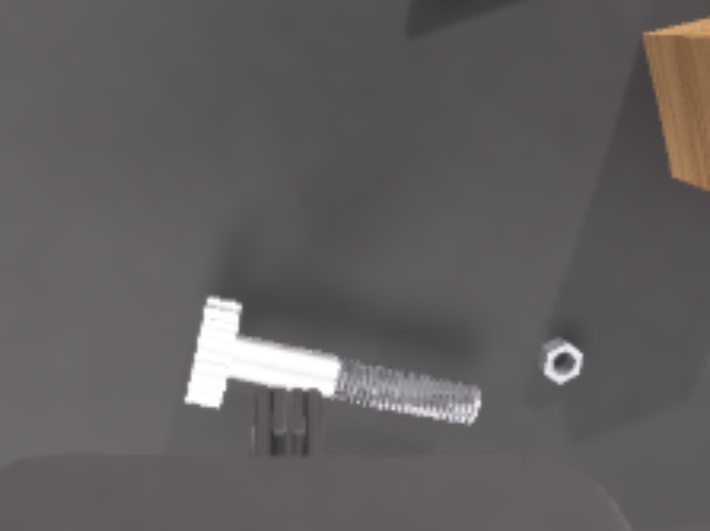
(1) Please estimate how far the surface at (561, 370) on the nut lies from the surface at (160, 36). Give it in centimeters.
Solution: Just about 12.5 cm.
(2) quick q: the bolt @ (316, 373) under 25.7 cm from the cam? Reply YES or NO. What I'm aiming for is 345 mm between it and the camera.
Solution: YES
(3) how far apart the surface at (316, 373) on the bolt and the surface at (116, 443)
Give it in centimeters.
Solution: approx 5.9 cm
